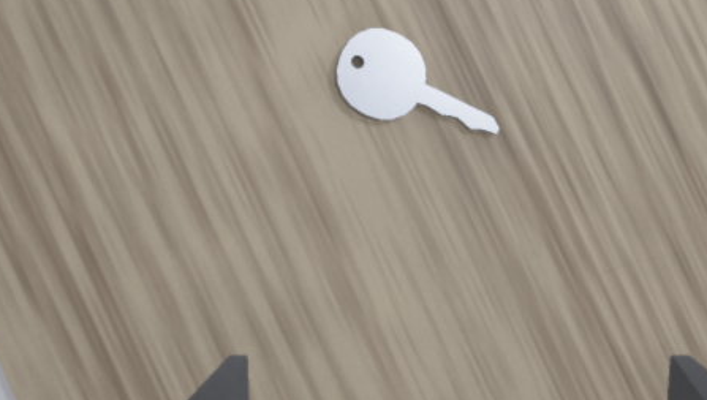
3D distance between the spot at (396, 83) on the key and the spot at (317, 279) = 6 cm
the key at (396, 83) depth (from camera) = 33 cm
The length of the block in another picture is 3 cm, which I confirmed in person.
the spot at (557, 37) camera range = 35 cm
